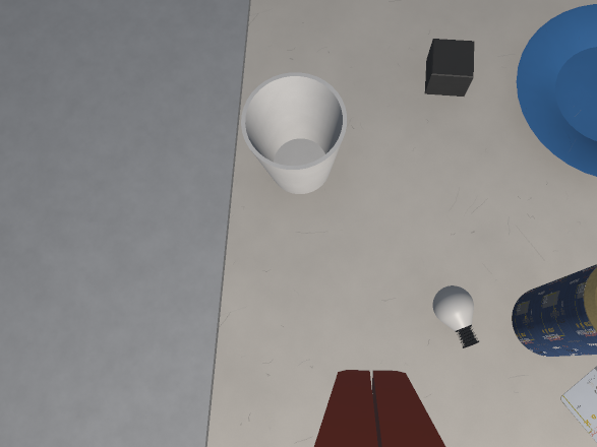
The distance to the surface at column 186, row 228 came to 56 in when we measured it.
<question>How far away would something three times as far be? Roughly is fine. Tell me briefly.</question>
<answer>It works out to 168 in.</answer>
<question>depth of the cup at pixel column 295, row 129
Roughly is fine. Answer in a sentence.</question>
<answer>The depth at the cup at pixel column 295, row 129 is 18 in.</answer>
